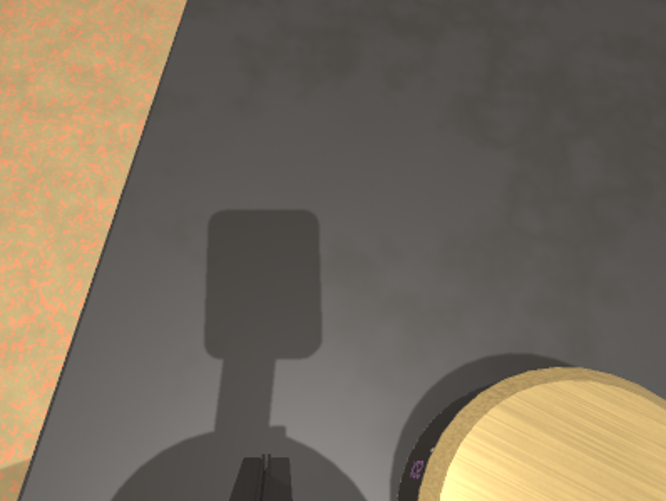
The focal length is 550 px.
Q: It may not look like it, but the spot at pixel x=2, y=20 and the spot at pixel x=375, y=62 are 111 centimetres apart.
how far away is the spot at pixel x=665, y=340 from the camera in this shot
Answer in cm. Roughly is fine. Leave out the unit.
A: 15
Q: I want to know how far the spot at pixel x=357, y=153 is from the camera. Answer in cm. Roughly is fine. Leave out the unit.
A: 17
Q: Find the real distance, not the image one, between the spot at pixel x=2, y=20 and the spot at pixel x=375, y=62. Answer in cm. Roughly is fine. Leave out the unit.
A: 111
